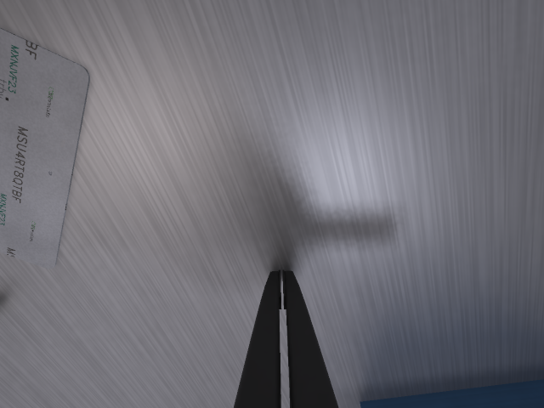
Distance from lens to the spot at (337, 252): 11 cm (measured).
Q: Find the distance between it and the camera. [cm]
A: 11 cm.
